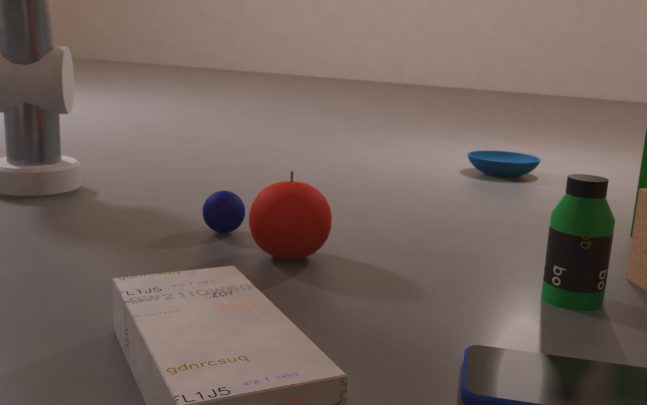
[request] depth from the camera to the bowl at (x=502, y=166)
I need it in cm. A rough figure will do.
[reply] 104 cm.
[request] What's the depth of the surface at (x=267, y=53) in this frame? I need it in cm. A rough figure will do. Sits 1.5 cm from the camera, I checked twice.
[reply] 1.5 cm can't be right. It looks like about 361 cm.
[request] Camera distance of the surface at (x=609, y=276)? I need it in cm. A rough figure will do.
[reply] 63 cm or so.
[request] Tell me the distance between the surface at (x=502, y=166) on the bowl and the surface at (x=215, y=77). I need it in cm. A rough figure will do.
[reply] Around 225 cm, point to point.
